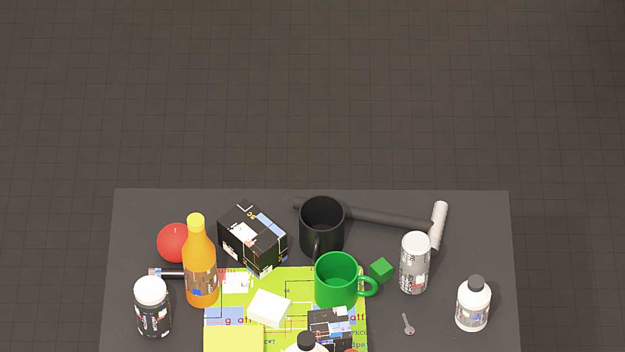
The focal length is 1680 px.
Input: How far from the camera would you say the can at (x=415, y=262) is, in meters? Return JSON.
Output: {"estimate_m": 3}
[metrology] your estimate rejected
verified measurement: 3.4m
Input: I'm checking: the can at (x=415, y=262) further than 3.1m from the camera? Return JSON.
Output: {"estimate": true}
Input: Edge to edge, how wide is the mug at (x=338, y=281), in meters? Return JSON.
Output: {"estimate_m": 0.1}
